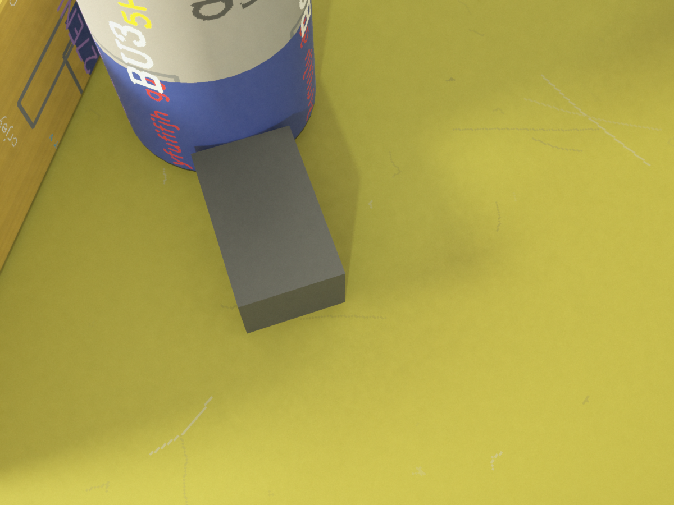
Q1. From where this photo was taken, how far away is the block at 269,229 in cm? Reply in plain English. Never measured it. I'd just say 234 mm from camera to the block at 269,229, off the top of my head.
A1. Maybe 22.6 cm.

